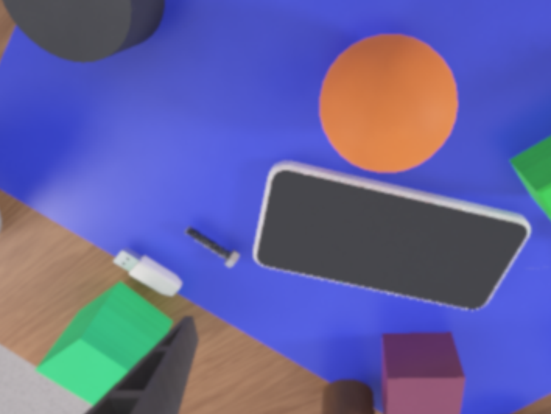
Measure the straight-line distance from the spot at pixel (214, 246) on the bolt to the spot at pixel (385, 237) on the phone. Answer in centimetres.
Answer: ~10.1 cm
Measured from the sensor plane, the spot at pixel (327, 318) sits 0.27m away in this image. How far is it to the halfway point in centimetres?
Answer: 13.5 cm
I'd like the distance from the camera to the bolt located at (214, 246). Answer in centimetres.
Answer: ~24.1 cm
